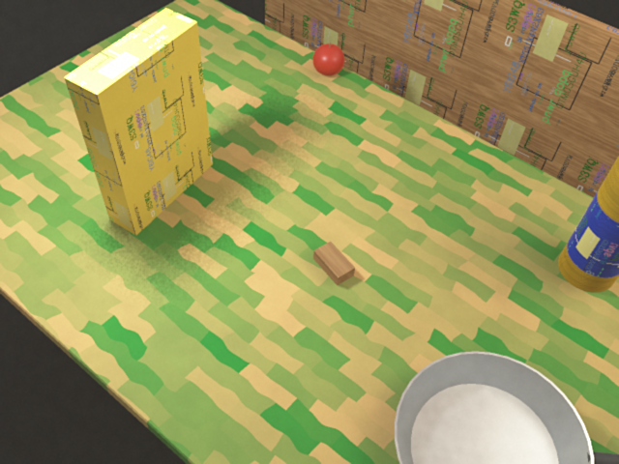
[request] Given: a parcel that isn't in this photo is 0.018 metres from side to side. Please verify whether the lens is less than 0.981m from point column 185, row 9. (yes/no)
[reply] No
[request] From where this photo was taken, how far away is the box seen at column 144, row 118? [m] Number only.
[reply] 0.879
